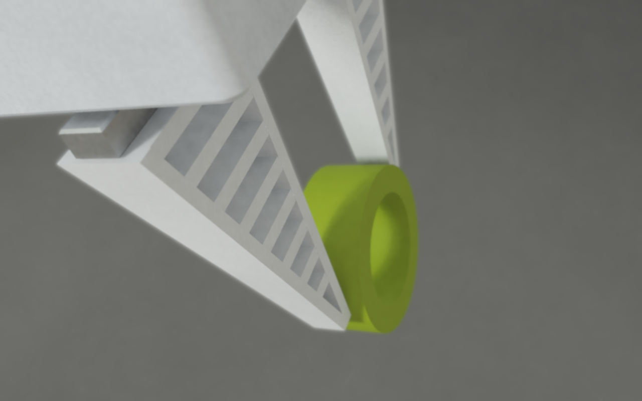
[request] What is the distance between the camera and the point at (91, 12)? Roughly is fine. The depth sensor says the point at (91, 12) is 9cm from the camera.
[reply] Based on your figure, 9cm.
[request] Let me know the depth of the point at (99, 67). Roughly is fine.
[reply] It's 10cm away.
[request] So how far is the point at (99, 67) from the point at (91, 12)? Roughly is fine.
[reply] I get 1cm.
